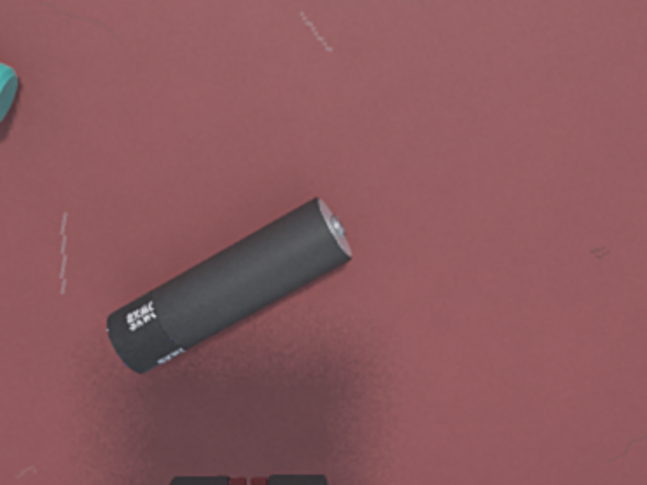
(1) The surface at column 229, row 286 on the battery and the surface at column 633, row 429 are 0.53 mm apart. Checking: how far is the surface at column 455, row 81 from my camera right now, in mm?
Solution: About 159 mm
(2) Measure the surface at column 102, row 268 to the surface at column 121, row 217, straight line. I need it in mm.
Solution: About 12 mm
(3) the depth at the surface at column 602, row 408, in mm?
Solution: About 182 mm
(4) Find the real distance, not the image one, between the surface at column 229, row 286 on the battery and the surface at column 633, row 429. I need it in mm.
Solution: That 0.53 mm doesn't fit this picture. I'd estimate 99 mm.
